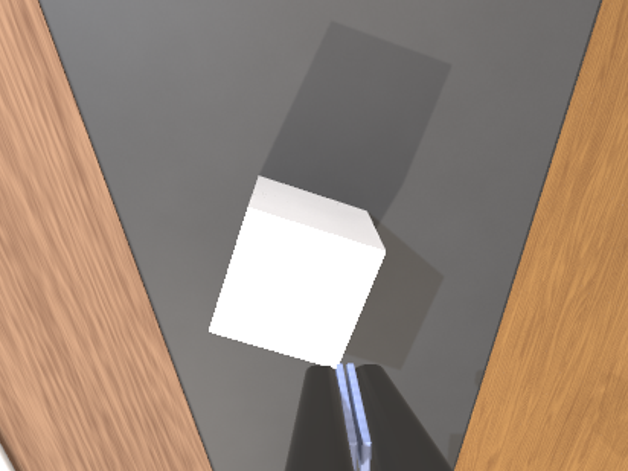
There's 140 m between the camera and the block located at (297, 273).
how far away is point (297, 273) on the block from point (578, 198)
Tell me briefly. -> Roughly 960 millimeters.
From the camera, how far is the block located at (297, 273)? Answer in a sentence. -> About 145 millimeters, going by the photo. Is 140 m a typo?
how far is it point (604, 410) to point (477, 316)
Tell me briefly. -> I get 1136 millimeters.
